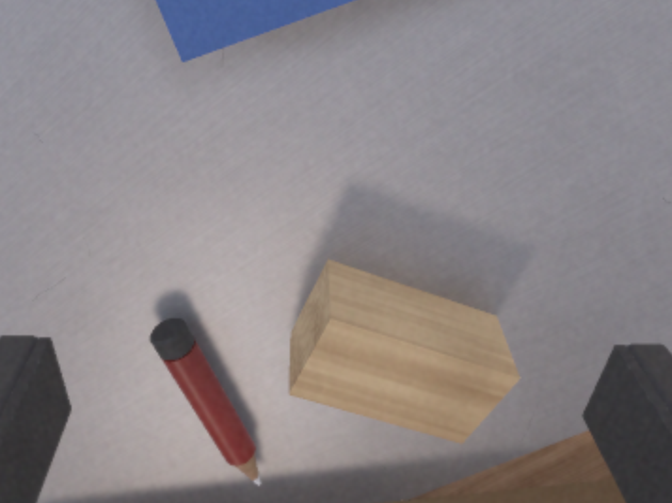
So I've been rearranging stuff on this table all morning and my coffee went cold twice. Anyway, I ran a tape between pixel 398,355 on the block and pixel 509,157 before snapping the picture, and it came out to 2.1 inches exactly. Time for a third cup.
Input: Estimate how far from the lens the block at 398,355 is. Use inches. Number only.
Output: 5.9
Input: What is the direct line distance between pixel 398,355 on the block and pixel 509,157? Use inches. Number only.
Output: 2.1
